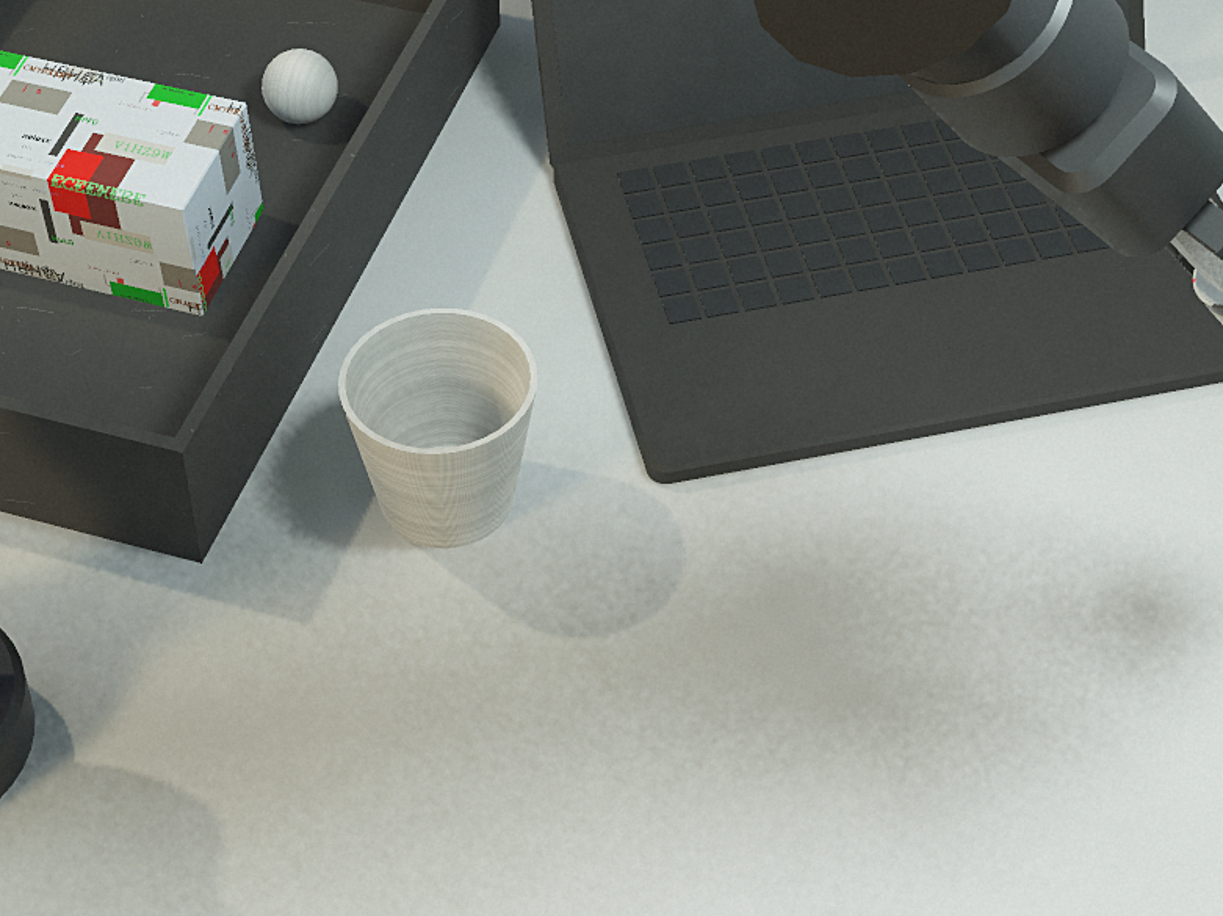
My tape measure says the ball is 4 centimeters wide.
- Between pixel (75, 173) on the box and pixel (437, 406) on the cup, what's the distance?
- 22 centimeters
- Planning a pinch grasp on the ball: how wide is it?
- 4 centimeters
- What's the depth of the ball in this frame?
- 147 centimeters
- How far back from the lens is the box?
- 135 centimeters
